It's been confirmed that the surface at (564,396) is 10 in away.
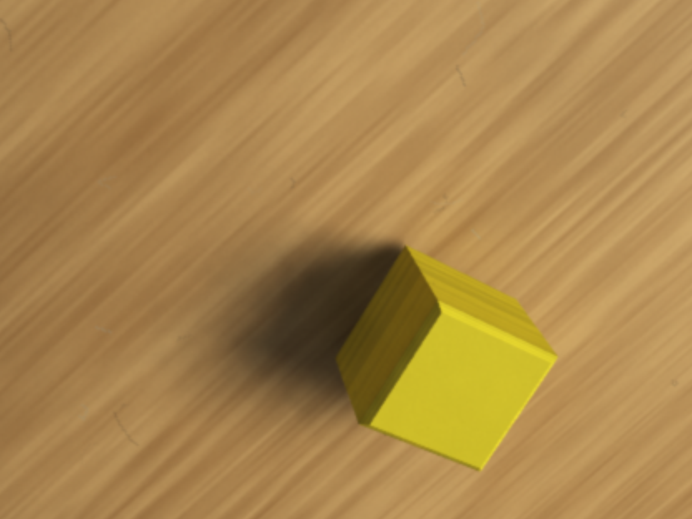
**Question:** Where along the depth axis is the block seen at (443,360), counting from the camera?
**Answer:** 8.2 in.

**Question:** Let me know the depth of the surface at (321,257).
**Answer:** 9 in.

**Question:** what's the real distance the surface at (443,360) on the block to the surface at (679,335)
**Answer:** 3 in.

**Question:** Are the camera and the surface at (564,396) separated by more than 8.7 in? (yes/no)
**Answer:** Yes.

